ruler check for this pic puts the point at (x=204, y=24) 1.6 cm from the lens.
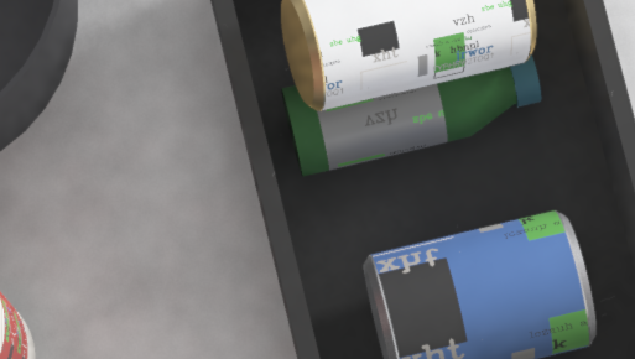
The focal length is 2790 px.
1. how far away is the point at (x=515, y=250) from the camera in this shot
1.45 metres
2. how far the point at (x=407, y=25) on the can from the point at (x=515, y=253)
0.13 metres
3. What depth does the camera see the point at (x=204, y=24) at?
1.6 cm can't be right. It looks like about 1.55 metres.
